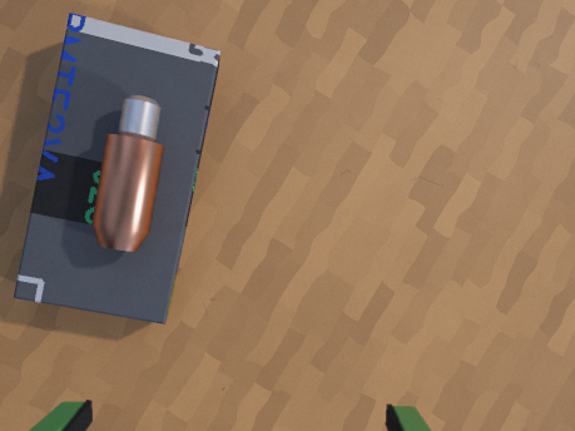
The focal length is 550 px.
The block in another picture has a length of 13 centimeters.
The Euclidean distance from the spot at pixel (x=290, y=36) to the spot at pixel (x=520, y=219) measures 12.3 centimeters.
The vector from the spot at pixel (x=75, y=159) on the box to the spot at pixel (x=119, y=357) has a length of 7.8 centimeters.
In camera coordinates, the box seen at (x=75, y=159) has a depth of 18.9 centimeters.
